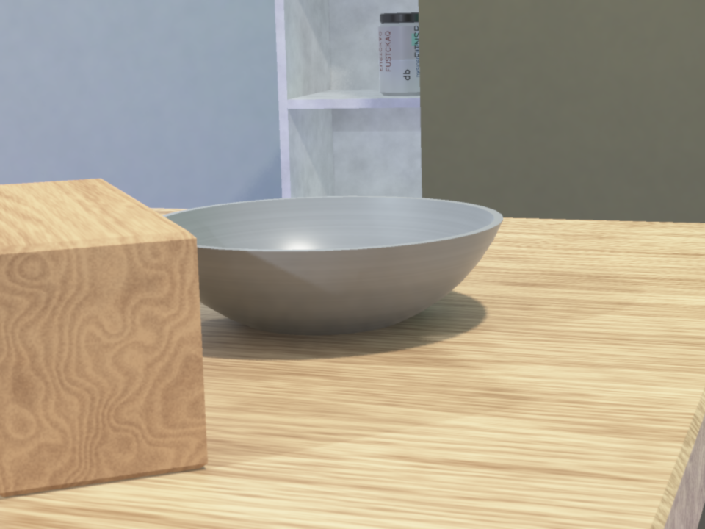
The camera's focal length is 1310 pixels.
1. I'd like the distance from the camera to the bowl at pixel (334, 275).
0.393m
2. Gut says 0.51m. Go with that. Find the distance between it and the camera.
0.393m
